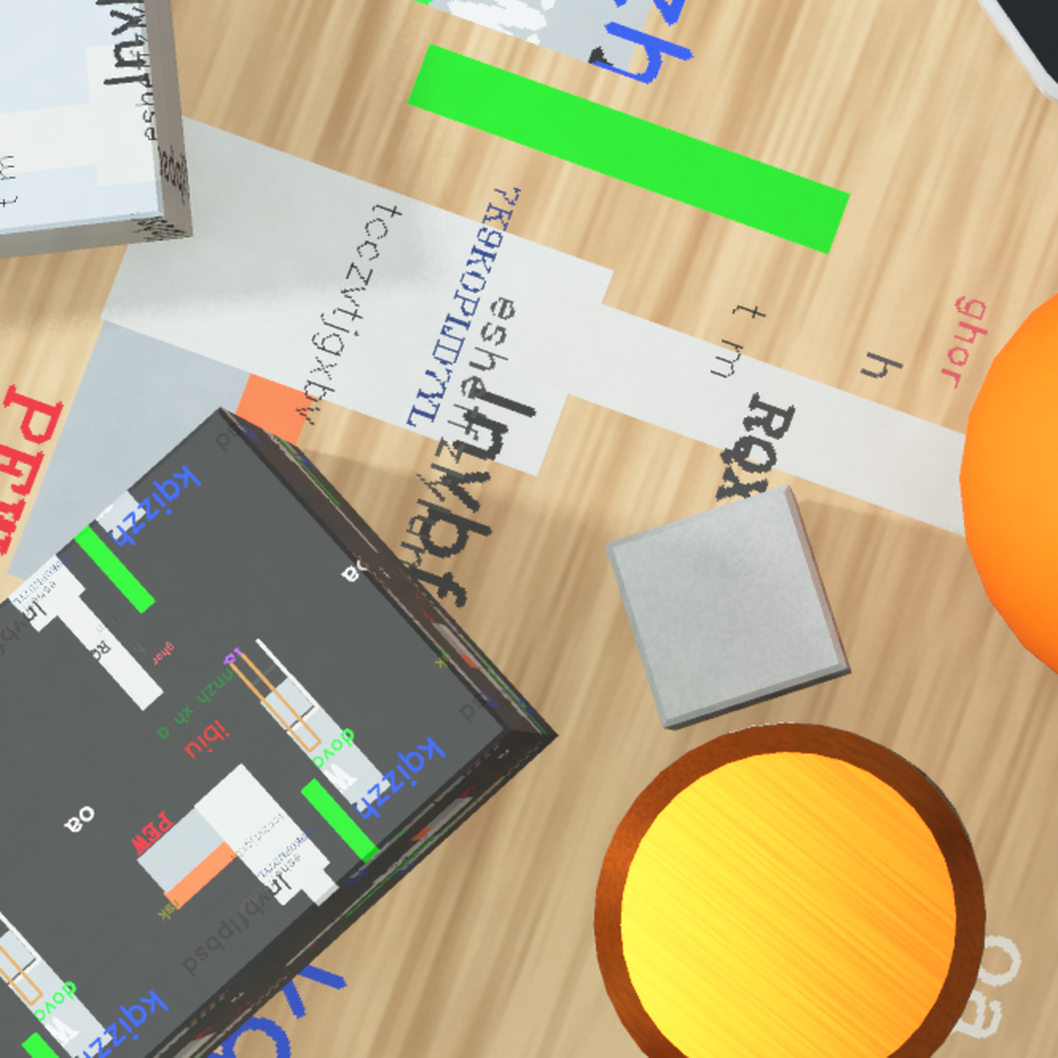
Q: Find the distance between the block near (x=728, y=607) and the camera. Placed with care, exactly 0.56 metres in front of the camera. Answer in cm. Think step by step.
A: Distance = 56.0 cm (your figure)
So the depth is 56.0 cm.
